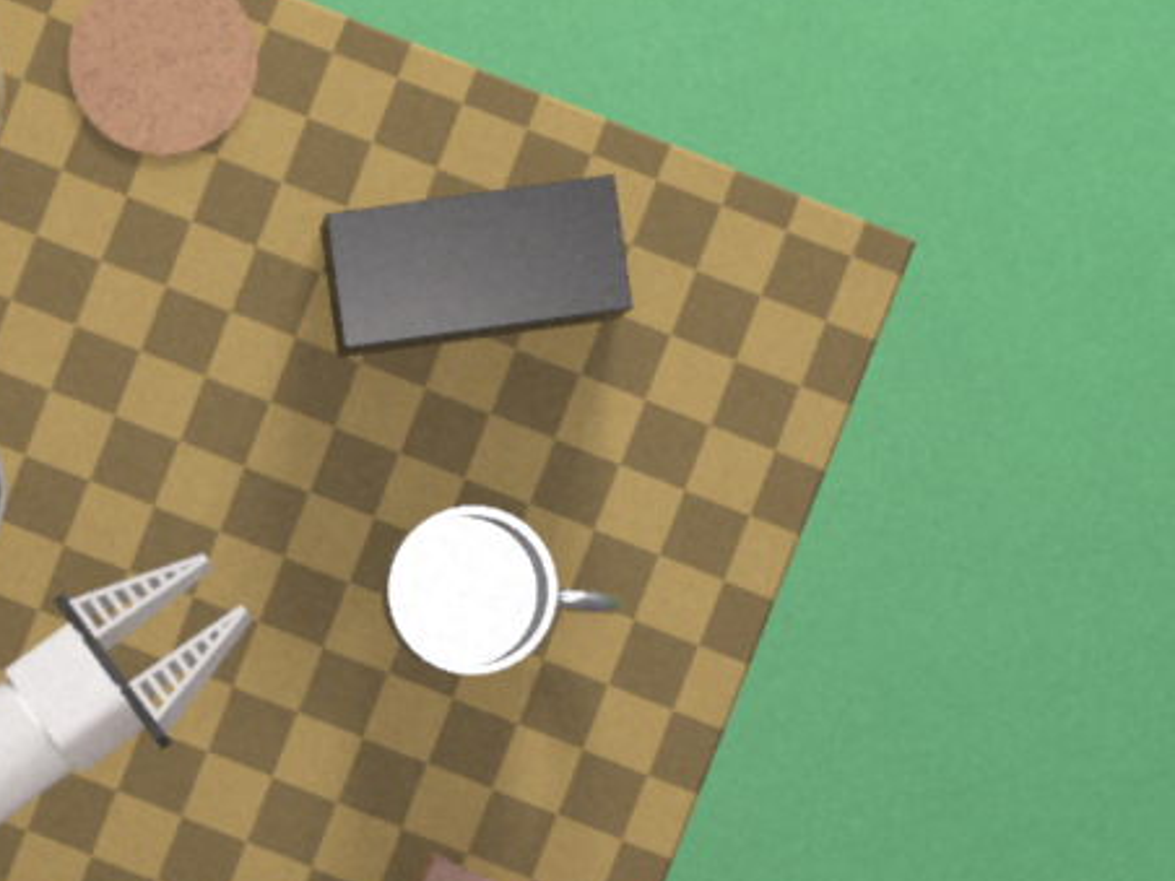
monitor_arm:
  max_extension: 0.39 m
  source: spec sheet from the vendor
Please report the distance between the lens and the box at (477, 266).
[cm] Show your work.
Real size ≈ 14.4 cm
Edges: (327, 286), (621, 245)
Size in the image = √((621 − 327)² + (286 − 245)²) = 297 px
Focal length ≈ 5060 px
Depth = focal length × real size / size in the image = 5060 × 14.4 / 297 = 245.3 cm
